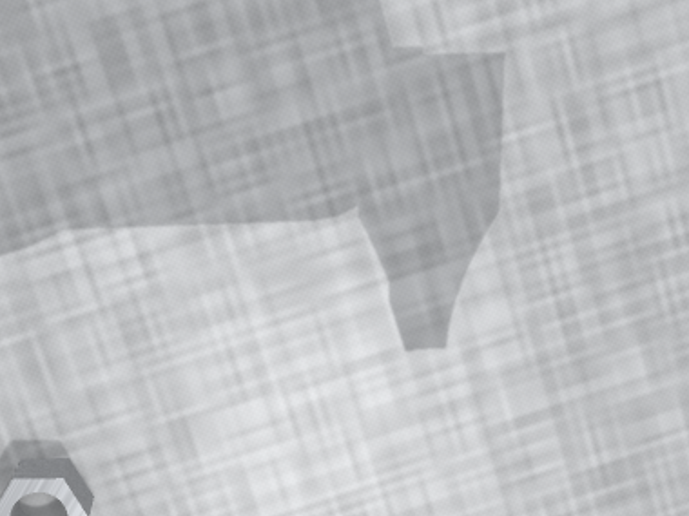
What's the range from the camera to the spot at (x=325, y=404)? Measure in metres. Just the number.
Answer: 0.166
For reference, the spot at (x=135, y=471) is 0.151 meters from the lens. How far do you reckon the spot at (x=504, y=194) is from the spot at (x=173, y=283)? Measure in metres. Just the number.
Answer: 0.062
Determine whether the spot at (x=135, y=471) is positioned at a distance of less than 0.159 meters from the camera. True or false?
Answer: True.
